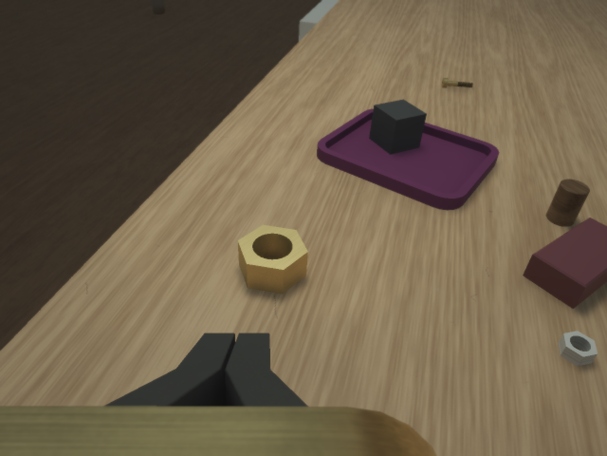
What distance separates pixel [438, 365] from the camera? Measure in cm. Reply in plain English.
Roughly 25.6 centimeters from the viewpoint.
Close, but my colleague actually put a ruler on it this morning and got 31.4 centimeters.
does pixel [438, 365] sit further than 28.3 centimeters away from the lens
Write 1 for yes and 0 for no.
1
